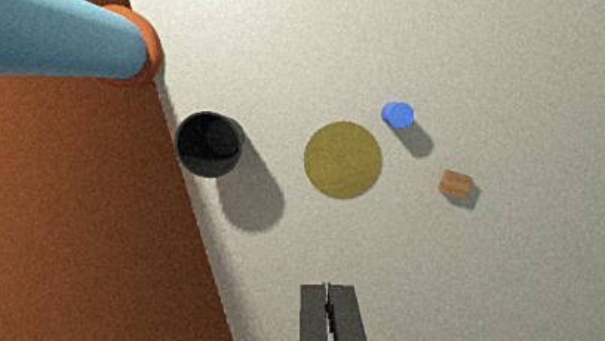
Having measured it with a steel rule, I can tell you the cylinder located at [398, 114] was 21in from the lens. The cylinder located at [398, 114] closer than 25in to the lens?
Yes
